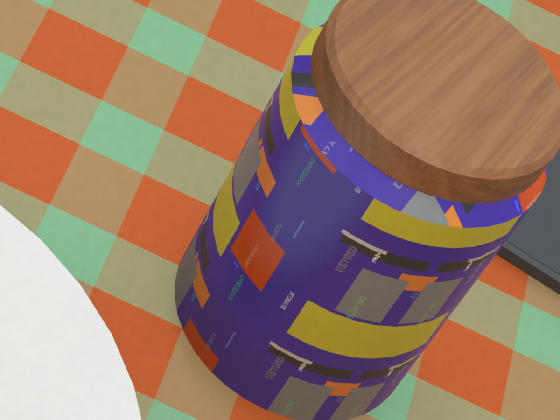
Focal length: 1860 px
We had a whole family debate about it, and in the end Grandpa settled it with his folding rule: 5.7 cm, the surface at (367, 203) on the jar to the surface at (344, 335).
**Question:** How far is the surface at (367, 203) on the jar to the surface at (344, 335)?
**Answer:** 5.7 cm.

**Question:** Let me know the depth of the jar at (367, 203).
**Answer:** 52.9 cm.

